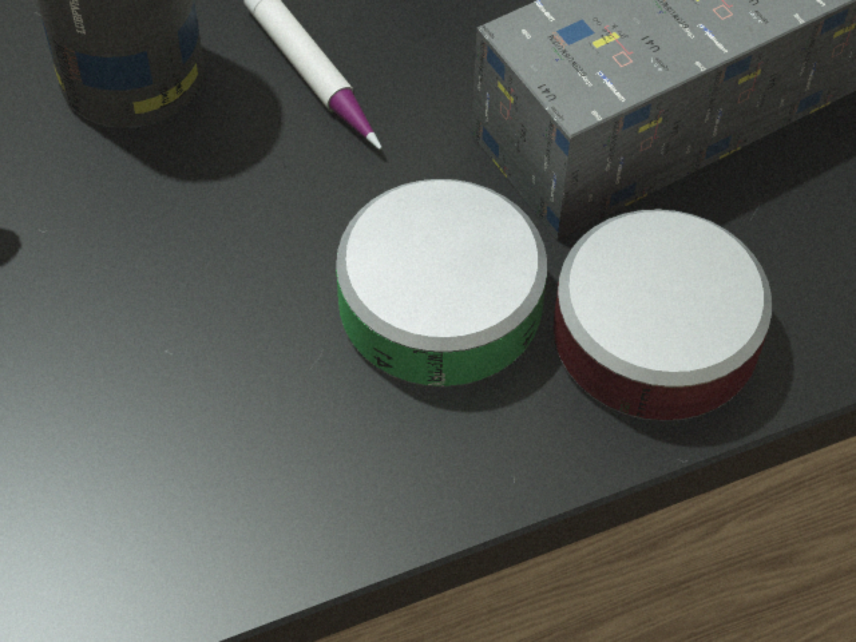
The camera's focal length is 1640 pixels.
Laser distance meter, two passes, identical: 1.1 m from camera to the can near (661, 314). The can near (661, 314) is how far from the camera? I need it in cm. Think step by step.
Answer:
Distance from the camera ≈ 110.0 cm (as stated)
There's nothing to calculate: the depth is 110.0 cm.
